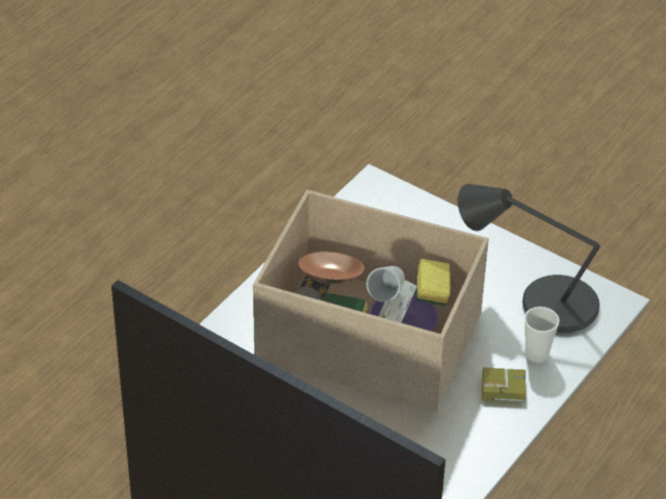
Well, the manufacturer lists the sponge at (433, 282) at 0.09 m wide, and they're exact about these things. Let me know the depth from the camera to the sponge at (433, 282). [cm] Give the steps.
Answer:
True size = 9.0 cm (from the question)
Opposite edges: (416, 282), (449, 282)
Size in pixels = 449 - 416 = 33 px
Focal length ≈ 1930 px
Depth = focal length · true size / size in pixels = 1930 · 9.0 / 33 = 526.4 cm
